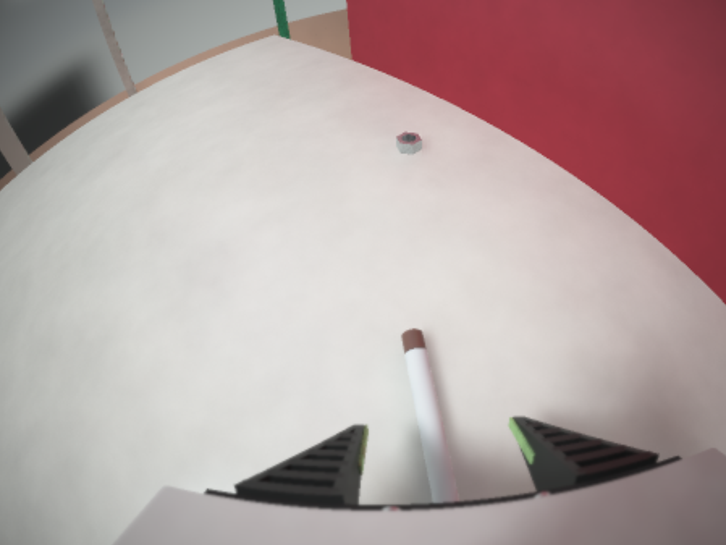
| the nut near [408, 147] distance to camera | 28.1 cm |
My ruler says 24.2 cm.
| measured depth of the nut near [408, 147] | 24.2 cm |
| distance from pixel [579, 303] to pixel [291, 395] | 14.9 cm |
